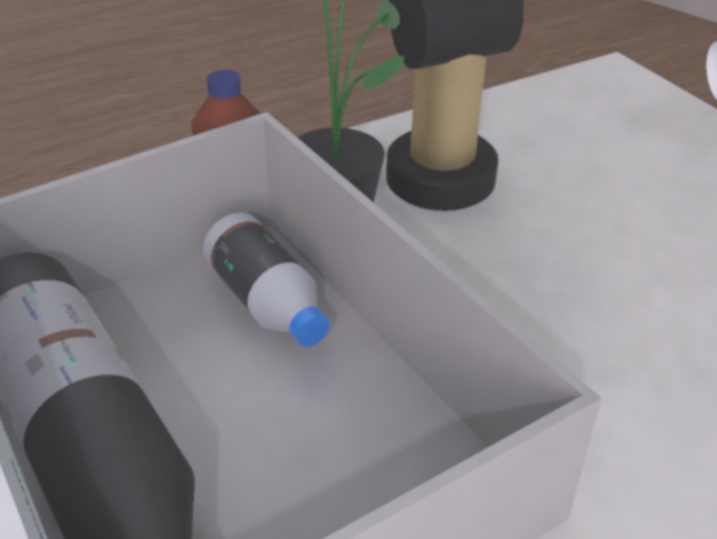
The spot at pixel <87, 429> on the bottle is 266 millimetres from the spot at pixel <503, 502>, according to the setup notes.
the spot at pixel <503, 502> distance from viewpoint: 550 millimetres
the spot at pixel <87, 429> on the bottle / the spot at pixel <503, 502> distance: 266 millimetres
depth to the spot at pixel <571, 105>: 1073 millimetres
